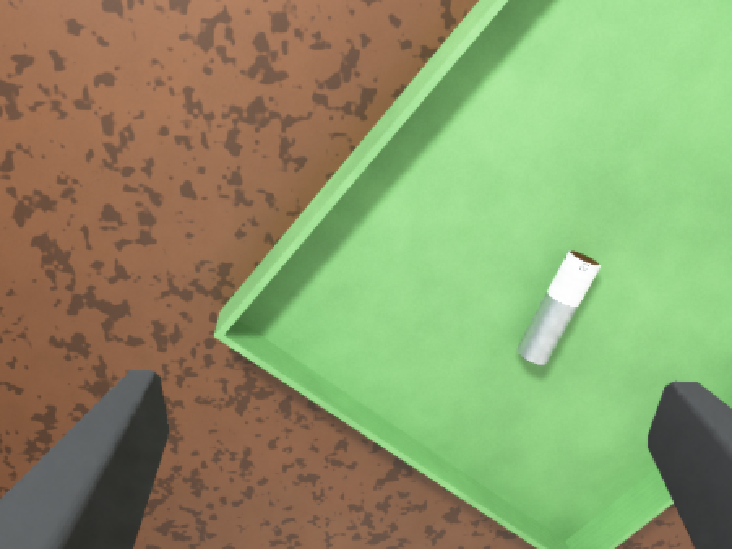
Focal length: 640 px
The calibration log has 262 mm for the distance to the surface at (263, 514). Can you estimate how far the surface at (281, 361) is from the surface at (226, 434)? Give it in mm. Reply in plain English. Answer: I get 46 mm.
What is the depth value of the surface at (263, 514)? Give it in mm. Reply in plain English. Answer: It's 262 mm away.
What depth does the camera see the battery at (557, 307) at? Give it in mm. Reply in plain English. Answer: It's 221 mm away.
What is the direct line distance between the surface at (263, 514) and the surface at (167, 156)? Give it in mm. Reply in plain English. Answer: Straight line: 152 mm.
